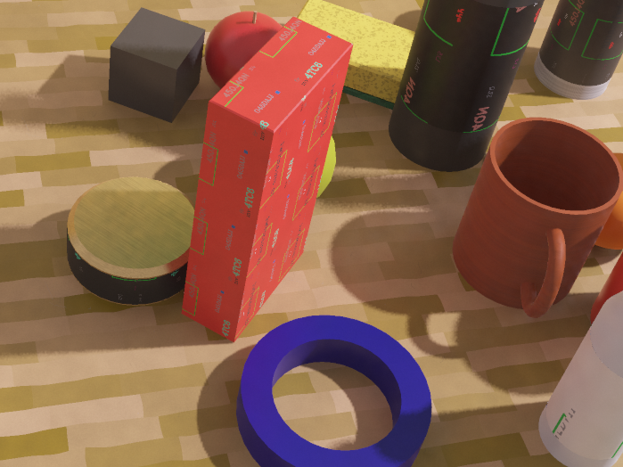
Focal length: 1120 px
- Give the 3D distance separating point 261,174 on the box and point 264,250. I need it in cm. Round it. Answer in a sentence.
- Between point 261,174 on the box and point 264,250, the distance is 8 centimeters.
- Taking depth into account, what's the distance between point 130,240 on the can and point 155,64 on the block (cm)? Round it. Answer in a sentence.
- The direct distance between point 130,240 on the can and point 155,64 on the block works out to 15 centimeters.
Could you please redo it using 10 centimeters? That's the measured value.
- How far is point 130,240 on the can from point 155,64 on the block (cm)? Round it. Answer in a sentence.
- The segment joining point 130,240 on the can and point 155,64 on the block has a length of 10 centimeters.
